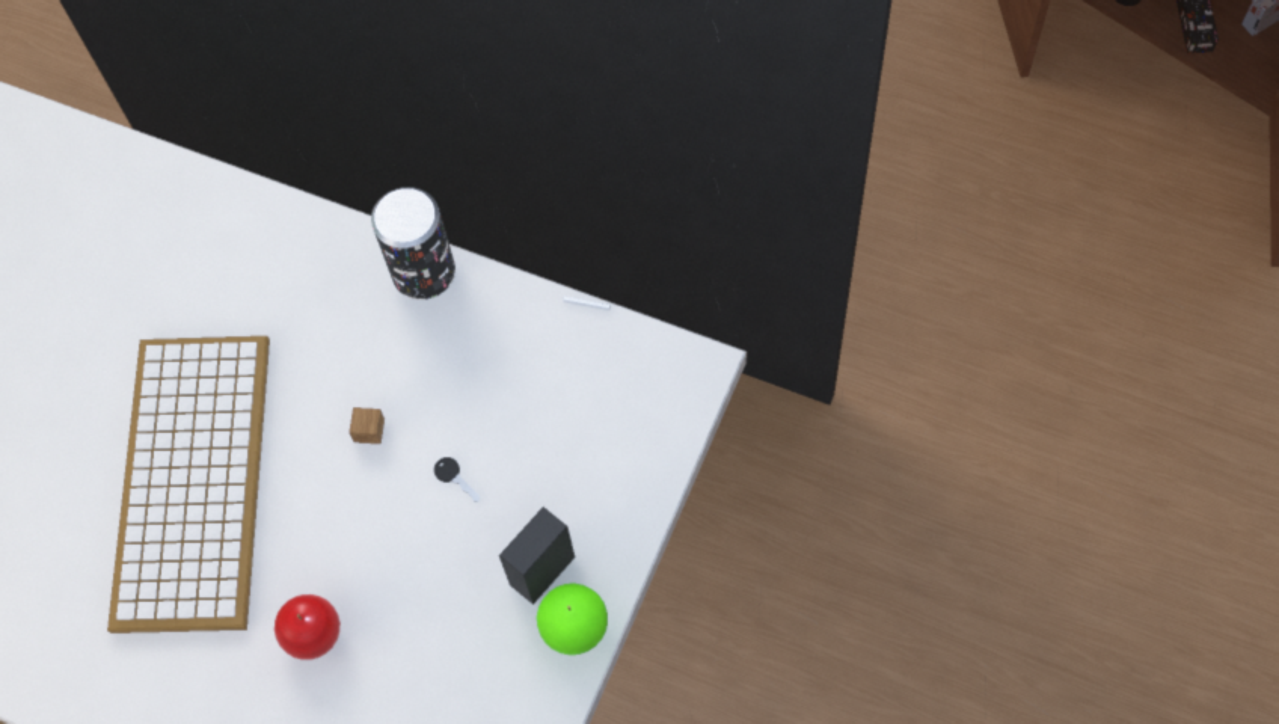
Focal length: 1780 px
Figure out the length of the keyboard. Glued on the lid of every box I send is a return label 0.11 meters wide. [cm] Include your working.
Depth: about 172.2 cm
Opposite edges: (177, 631), (200, 338)
Size in pixels = sqrt((200 - 177)^2 + (631 - 338)^2) = 294 px
Real size = depth * size in pixels / focal length = 172.2 * 294 / 1780 = 28.4 cm
